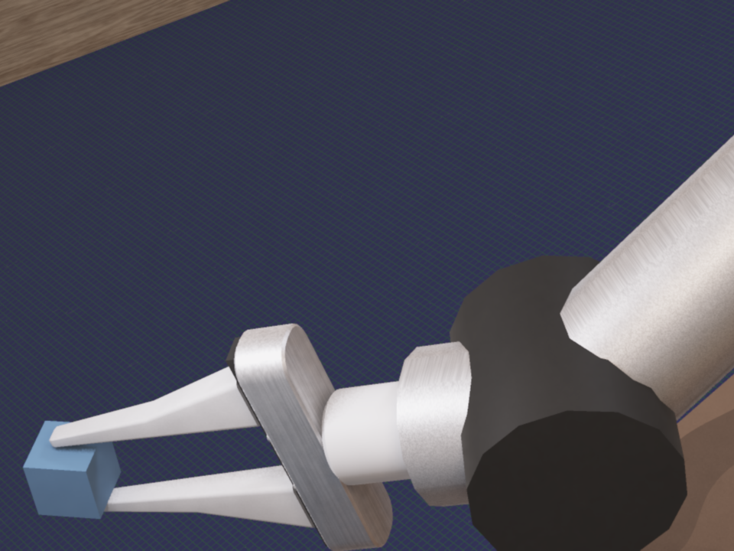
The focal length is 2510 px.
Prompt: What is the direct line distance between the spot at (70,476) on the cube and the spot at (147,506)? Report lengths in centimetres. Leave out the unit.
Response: 4.5

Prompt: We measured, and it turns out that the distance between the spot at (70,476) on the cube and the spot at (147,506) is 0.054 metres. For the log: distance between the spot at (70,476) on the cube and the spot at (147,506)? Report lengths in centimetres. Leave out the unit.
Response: 5.4

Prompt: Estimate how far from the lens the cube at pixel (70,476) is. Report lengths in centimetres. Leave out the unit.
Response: 154.3

